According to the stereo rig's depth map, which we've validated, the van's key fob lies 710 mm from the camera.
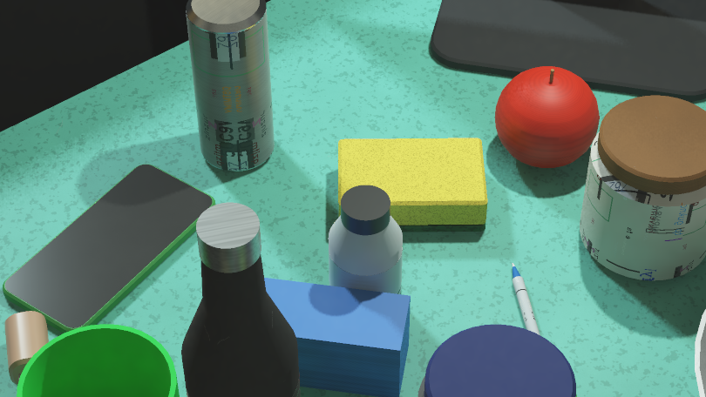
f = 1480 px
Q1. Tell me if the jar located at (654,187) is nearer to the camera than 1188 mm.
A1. Yep.

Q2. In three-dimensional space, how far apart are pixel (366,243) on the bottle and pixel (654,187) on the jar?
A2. 183 mm.

